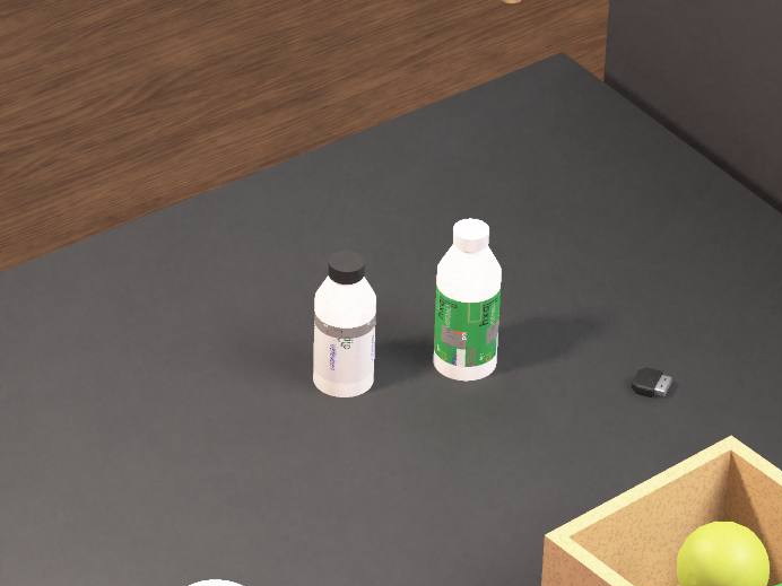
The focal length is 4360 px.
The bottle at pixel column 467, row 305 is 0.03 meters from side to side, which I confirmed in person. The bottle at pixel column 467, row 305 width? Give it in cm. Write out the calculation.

Physical size ~ 3.0 cm, as given
No estimate is needed, so the answer is 3.0 cm.
